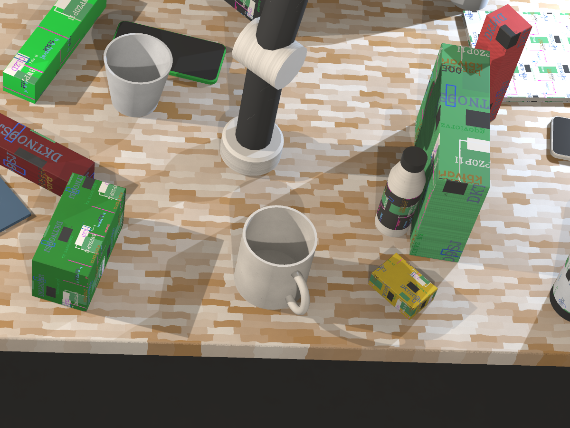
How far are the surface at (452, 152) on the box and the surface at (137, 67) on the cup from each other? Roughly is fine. 0.4 m
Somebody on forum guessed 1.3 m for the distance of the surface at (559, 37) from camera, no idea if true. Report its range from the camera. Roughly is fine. 2 m
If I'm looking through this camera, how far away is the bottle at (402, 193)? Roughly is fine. 1.7 m
